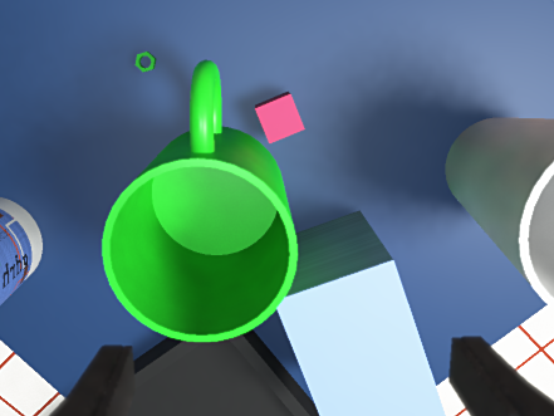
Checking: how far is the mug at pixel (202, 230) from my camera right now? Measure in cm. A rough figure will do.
The depth is 30cm.
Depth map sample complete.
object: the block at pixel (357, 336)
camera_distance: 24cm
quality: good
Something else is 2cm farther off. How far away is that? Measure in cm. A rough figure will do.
That would be 26cm.
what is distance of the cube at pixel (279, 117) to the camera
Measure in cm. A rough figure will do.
The camera is 26cm from the cube at pixel (279, 117).
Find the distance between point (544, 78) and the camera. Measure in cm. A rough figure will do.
It's 28cm away.
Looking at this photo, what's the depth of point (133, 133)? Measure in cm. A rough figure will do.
That's 28cm.
